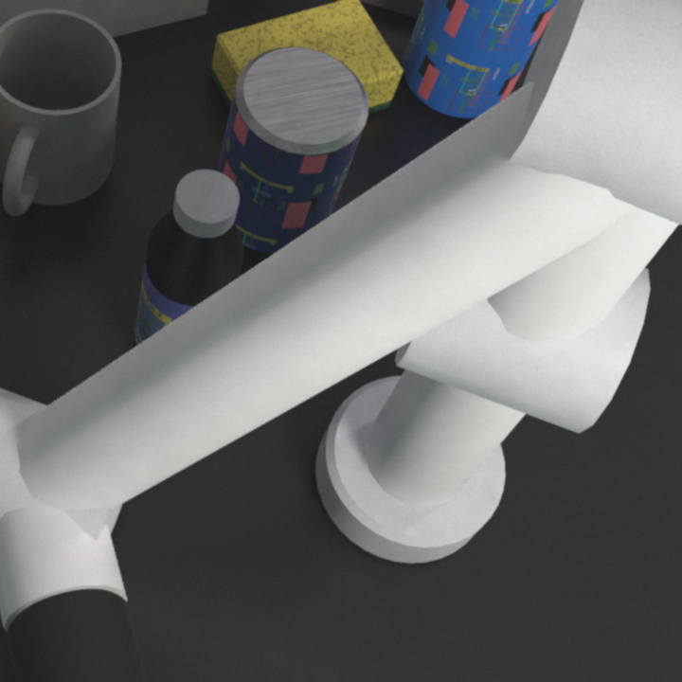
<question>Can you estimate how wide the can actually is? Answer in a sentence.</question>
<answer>That'd be about 71 mm.</answer>
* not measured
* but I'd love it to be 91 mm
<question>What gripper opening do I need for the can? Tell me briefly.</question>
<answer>Around 71 mm, I'd say.</answer>
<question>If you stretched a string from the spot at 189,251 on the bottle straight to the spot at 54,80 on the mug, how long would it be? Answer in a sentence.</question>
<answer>That's roughly 218 mm.</answer>
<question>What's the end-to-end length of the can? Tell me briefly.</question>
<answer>Somewhere around 125 mm.</answer>
